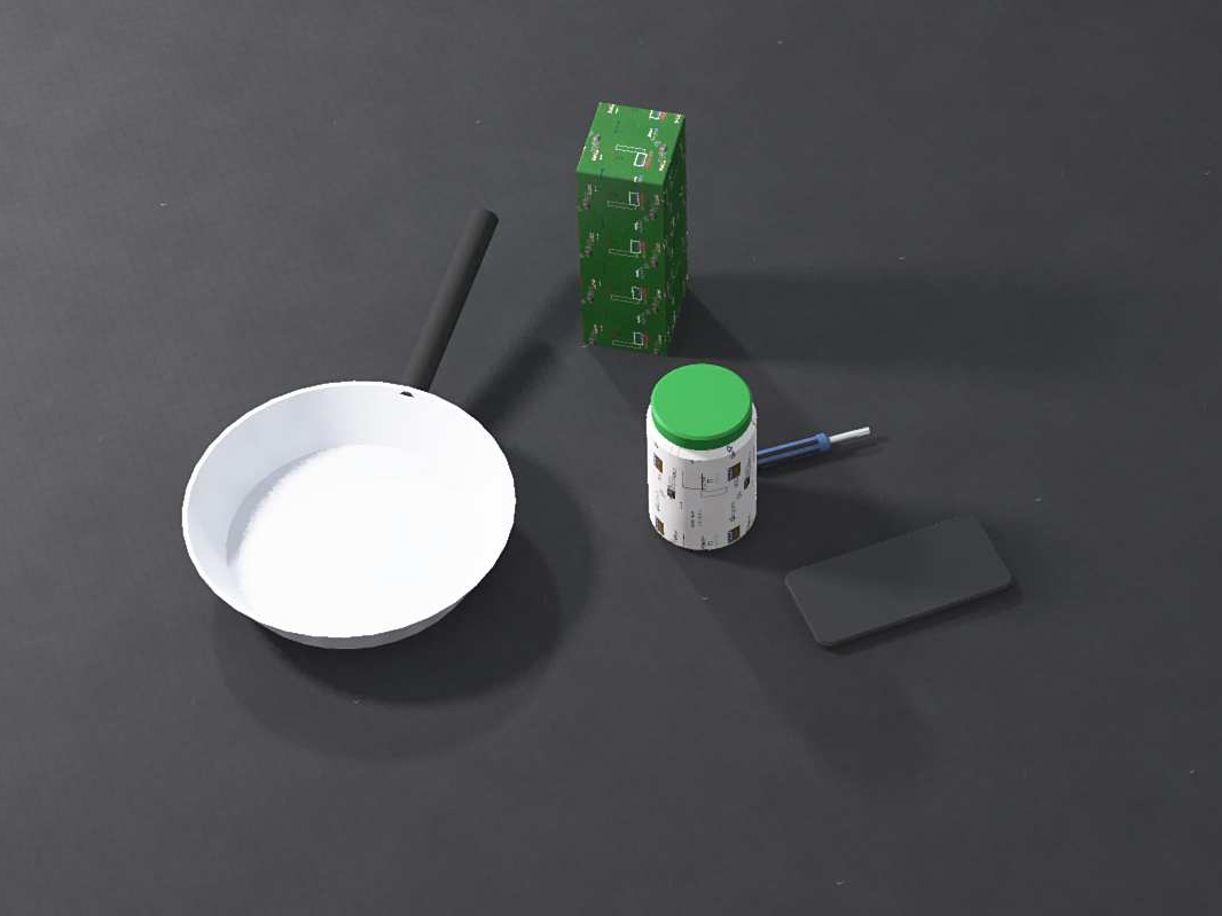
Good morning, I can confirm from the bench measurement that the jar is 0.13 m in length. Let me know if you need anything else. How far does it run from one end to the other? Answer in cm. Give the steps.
Physical size = 13.0 cm, as given
So the length is 13.0 cm.
